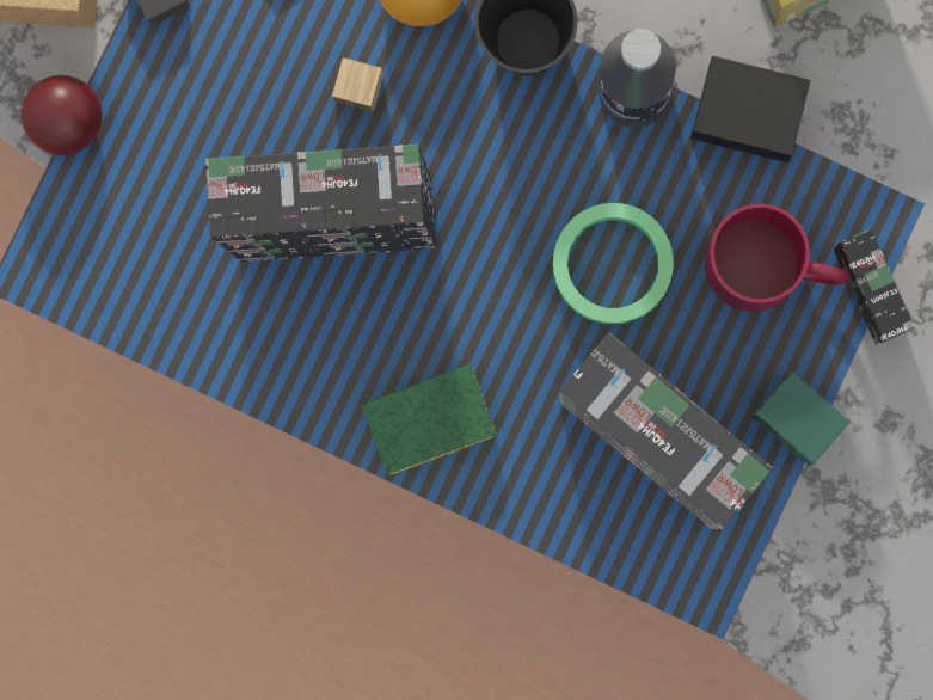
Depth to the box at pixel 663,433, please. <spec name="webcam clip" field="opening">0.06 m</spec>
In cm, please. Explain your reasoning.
Real span ≈ 16.1 cm
Endpoints: (582, 365), (745, 501)
Span in pixels = sqrt((745 - 582)^2 + (501 - 365)^2) = 212 px
Focal length ≈ 2980 px
Distance = focal length * real span / span in pixels = 2980 * 16.1 / 212 = 226.3 cm
